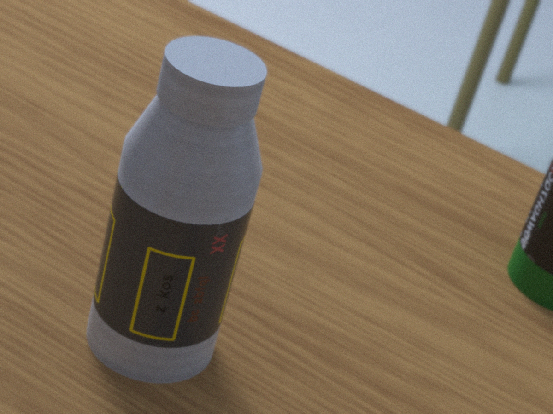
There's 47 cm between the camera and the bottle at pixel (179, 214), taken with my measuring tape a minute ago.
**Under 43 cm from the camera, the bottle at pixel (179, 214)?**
No

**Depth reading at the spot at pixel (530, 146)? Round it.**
279 cm

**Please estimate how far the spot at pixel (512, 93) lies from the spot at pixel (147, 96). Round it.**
239 cm

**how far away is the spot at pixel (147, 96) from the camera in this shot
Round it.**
73 cm

